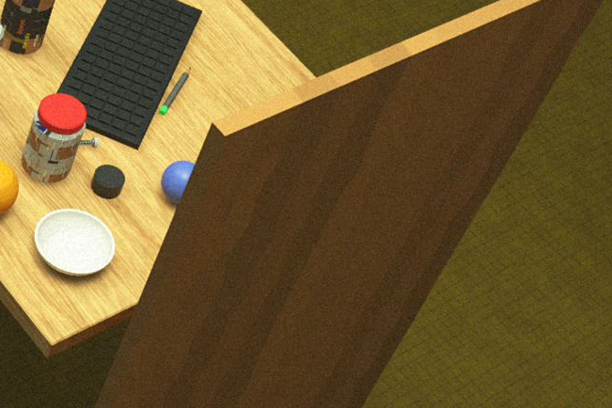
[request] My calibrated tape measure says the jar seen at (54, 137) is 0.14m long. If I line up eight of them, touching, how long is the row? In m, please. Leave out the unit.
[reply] 1.12
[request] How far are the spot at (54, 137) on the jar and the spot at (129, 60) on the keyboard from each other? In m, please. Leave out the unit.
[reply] 0.33
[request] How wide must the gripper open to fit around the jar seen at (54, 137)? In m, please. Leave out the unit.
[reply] 0.08
